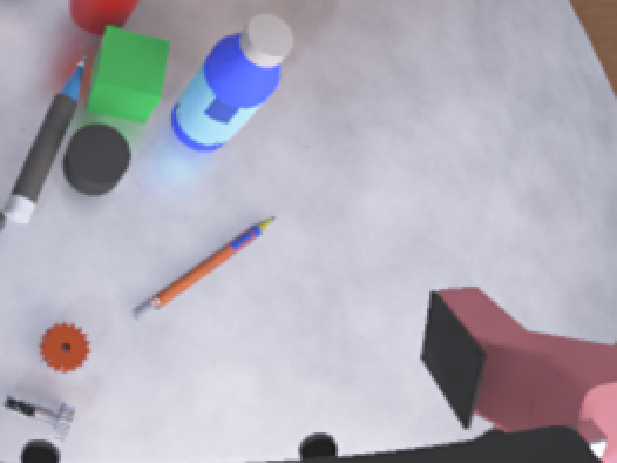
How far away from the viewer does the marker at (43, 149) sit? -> 41.3 cm
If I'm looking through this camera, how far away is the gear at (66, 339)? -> 39 cm
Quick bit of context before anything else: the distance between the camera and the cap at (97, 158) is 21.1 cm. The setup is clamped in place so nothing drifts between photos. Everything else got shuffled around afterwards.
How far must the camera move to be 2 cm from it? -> 19.1 cm
